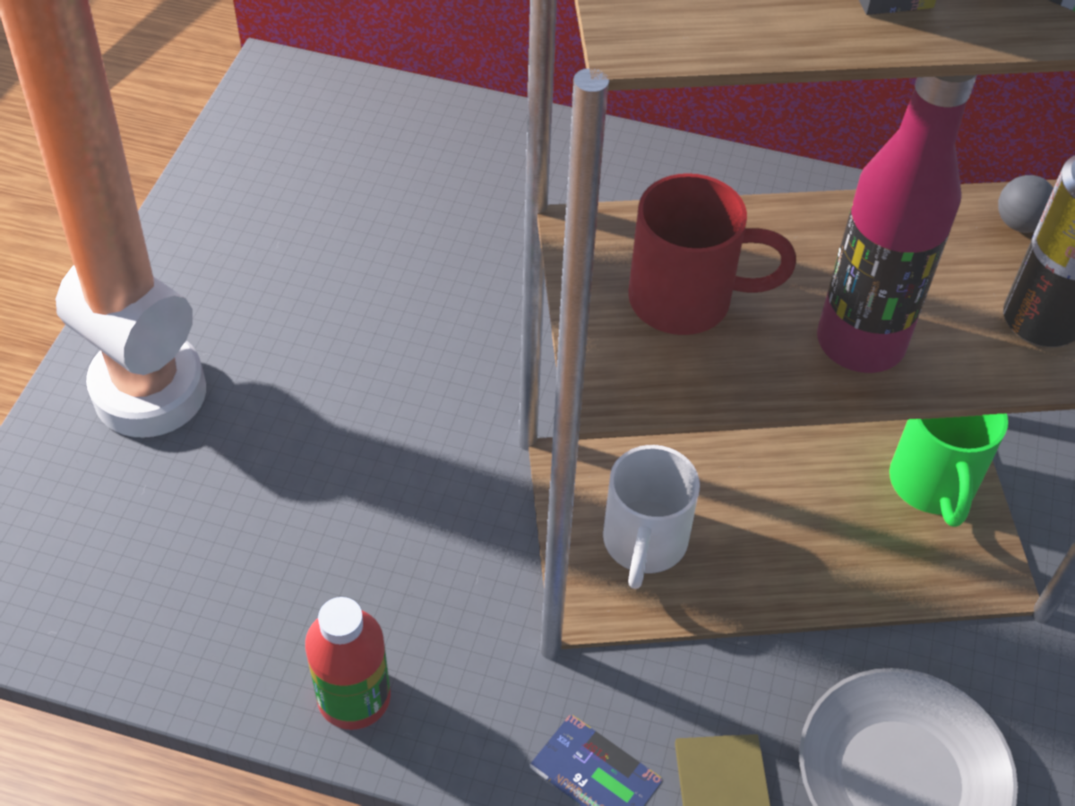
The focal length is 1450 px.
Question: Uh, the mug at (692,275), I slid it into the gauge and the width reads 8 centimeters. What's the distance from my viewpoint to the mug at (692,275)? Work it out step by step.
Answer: True size = 8.0 cm (as stated)
Edges: (629, 288), (746, 215)
Size in pixels = sqrt((746 - 629)^2 + (288 - 215)^2) = 138 px
Distance from the camera = focal length * true size / size in pixels = 1450 * 8.0 / 138 = 84.1 cm
